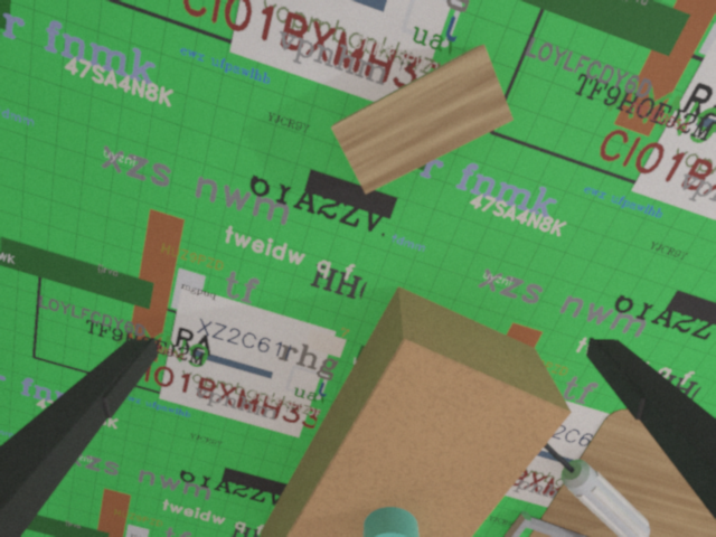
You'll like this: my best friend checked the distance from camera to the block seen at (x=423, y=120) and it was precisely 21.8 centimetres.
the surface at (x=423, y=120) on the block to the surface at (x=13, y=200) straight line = 21.8 centimetres.
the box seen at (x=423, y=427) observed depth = 23.2 centimetres.
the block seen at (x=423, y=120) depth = 21.8 centimetres.
